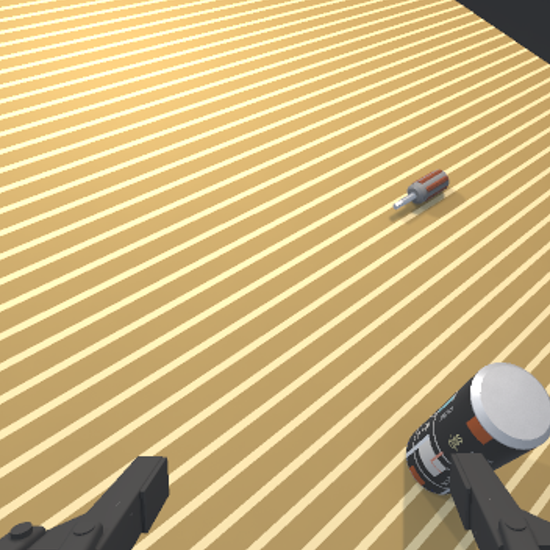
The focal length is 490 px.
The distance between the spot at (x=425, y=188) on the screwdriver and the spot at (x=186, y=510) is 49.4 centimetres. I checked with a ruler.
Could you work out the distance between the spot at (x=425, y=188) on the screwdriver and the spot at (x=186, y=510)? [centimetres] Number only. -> 49.4
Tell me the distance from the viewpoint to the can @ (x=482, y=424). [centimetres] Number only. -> 35.3
